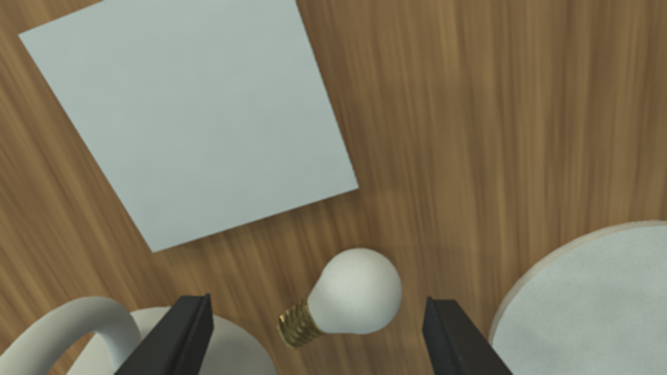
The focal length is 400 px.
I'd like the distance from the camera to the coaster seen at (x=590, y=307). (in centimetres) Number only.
15.4

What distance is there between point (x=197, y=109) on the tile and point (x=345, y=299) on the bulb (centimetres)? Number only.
7.2

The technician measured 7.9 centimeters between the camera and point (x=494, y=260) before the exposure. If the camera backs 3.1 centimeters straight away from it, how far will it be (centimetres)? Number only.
11

